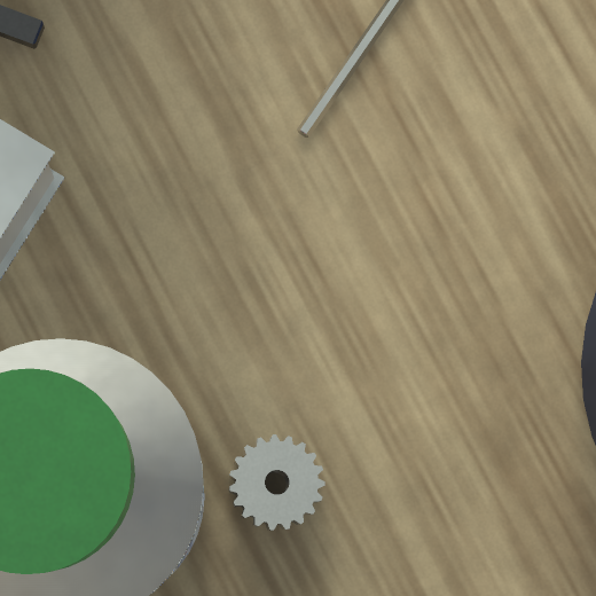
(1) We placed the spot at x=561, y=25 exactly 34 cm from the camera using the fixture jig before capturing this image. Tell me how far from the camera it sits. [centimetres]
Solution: 34
